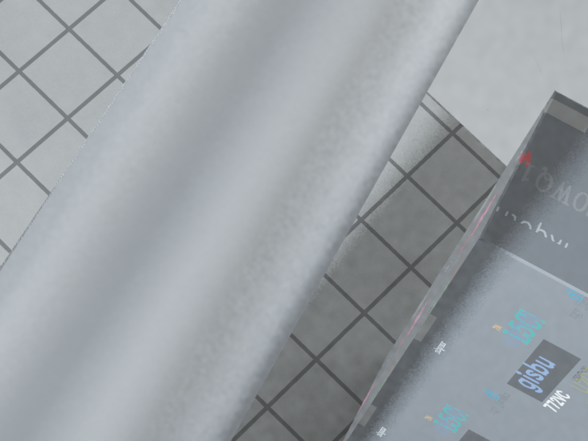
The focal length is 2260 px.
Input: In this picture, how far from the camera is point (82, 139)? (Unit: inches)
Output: Somewhere near 39.8 inches.
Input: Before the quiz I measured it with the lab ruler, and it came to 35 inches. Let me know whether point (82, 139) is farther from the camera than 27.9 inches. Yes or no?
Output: Yes.
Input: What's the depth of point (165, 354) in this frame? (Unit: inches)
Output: 13.9 inches.
